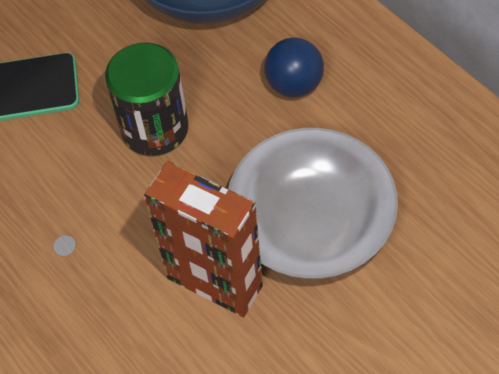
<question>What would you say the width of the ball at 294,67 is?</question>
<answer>6.3 cm.</answer>
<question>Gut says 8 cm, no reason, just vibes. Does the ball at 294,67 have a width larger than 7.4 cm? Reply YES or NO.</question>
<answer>NO.</answer>
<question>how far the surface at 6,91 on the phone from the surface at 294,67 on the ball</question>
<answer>32.5 cm.</answer>
